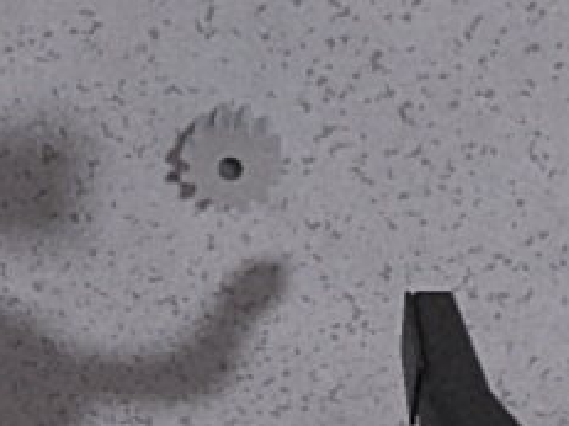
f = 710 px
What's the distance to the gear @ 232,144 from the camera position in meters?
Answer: 0.161
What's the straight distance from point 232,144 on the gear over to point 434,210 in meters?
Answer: 0.058
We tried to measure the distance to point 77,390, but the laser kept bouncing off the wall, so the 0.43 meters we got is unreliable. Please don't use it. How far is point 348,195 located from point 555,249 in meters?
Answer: 0.062
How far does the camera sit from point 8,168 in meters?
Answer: 0.178
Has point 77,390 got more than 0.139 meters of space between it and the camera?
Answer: Yes.
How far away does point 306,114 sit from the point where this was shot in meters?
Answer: 0.171
